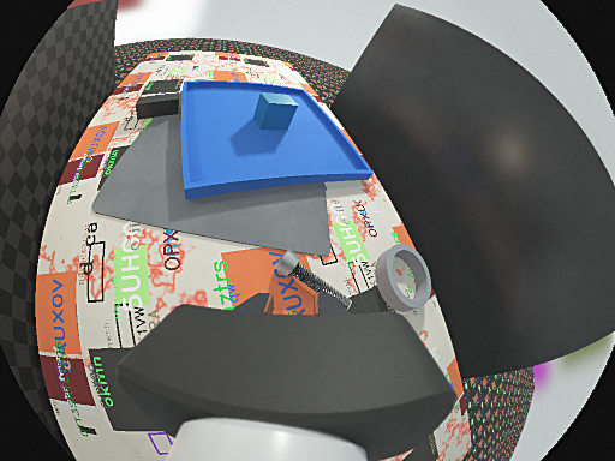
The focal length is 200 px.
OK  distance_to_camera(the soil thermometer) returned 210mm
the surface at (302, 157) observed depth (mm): 311
